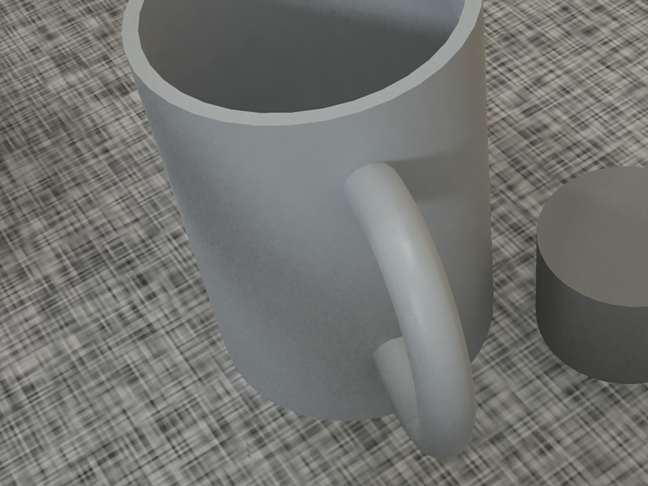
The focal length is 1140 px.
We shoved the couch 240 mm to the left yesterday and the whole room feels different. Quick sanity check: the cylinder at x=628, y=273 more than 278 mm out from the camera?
no
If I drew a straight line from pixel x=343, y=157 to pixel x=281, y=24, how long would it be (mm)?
approximately 65 mm
